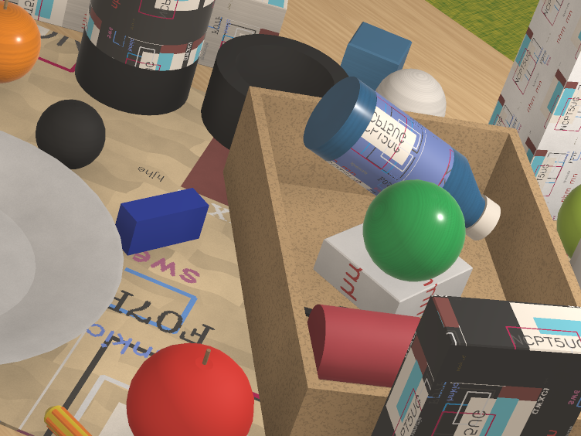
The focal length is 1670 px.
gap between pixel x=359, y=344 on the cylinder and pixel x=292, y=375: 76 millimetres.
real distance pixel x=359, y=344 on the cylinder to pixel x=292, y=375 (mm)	76
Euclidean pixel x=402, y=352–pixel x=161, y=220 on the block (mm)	186
